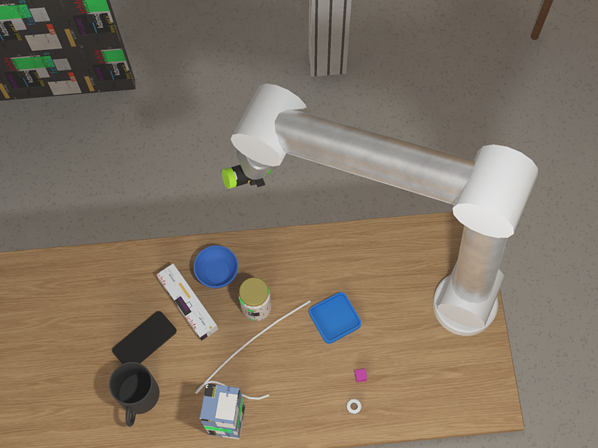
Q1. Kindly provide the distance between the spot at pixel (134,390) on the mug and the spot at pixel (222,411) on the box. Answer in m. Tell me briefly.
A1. It's about 0.3 m.

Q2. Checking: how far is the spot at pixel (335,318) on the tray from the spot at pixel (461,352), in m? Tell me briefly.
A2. Roughly 0.29 m.

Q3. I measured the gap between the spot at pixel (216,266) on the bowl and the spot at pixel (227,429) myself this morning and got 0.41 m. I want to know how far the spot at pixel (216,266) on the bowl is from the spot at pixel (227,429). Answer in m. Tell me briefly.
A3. 0.41 m, going by the figure you gave.

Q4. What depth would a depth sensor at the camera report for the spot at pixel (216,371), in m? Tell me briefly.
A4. Depth: 2.19 m.

